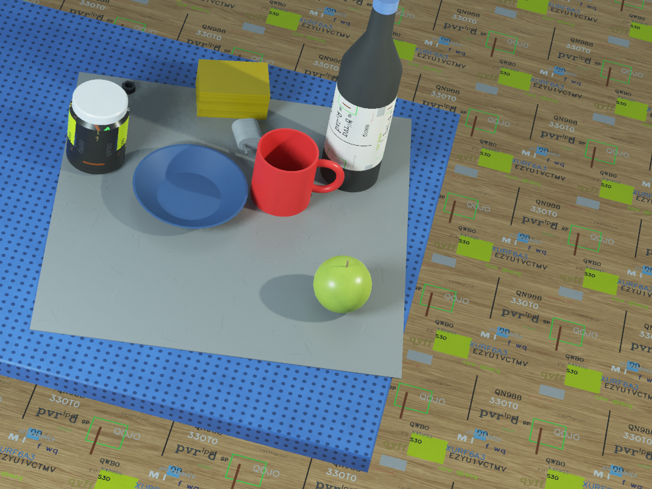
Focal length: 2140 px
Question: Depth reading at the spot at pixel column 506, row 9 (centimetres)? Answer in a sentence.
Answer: The camera sees the spot at pixel column 506, row 9 at a depth of 414 cm.

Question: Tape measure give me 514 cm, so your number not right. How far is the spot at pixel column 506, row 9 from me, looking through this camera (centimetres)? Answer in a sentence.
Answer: The z-distance from the camera to the spot at pixel column 506, row 9 is 514 cm.

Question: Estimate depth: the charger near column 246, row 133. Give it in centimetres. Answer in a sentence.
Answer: The z-distance from the camera to the charger near column 246, row 133 is 339 cm.

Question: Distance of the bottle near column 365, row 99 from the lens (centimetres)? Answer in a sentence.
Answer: Relative to the camera, the bottle near column 365, row 99 sits at a depth of 323 cm.

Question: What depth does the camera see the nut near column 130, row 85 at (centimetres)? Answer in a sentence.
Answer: In camera coordinates, the nut near column 130, row 85 has a depth of 346 cm.

